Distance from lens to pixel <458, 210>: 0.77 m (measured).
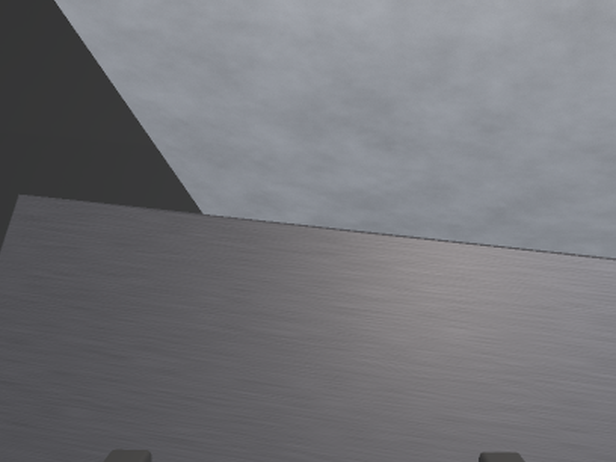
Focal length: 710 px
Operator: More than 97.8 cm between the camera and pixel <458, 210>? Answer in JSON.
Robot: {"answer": false}
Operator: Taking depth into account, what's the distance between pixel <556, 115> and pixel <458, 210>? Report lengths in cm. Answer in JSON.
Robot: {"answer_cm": 22.5}
